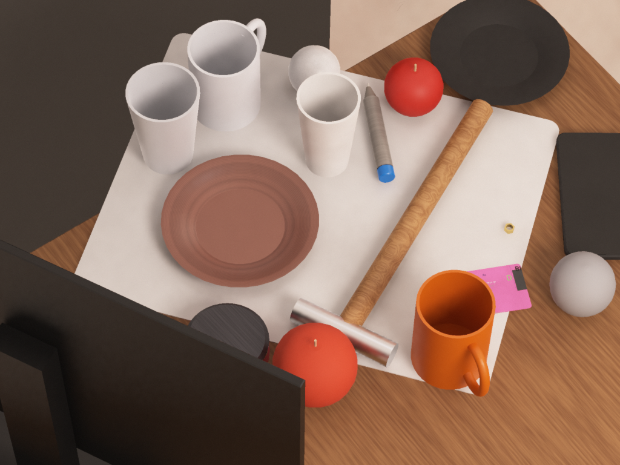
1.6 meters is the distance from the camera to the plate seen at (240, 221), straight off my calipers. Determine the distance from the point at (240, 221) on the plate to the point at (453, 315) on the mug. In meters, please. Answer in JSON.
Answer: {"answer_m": 0.19}
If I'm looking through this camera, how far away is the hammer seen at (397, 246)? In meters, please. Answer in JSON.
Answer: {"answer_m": 1.57}
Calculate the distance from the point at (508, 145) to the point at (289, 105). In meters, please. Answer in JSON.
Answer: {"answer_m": 0.18}
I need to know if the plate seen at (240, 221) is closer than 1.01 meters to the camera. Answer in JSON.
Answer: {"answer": false}
